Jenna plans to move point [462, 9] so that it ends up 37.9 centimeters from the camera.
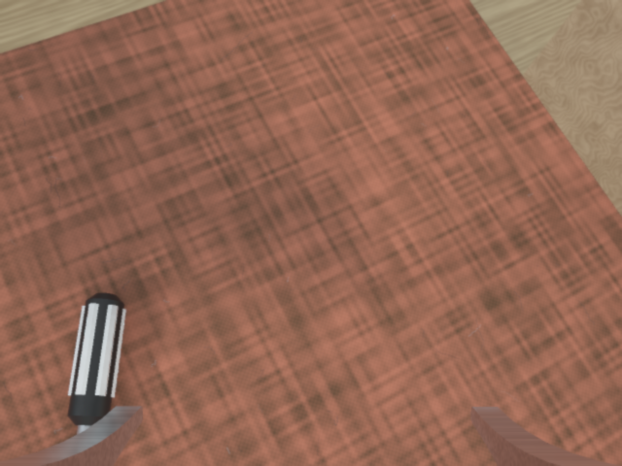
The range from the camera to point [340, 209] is 26.1 centimeters.
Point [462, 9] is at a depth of 30.7 centimeters.
